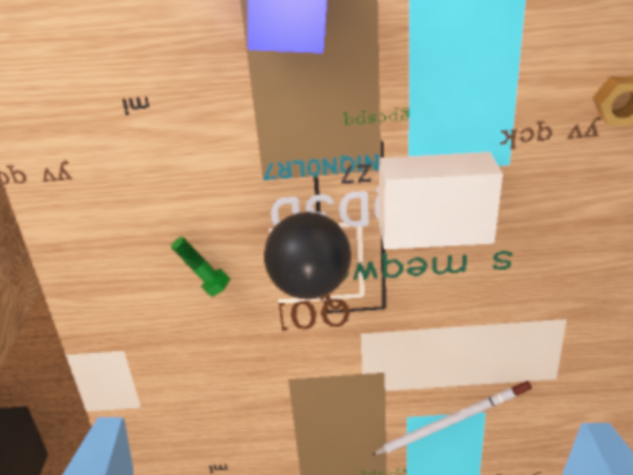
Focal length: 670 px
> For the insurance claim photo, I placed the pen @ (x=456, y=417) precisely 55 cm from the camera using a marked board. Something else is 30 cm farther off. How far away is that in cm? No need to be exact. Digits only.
85
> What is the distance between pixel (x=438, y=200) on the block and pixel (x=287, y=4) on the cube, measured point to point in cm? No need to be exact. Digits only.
15
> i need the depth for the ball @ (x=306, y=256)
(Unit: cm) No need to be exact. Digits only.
41
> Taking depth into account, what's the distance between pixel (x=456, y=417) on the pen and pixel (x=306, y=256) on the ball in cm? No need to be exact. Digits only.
23
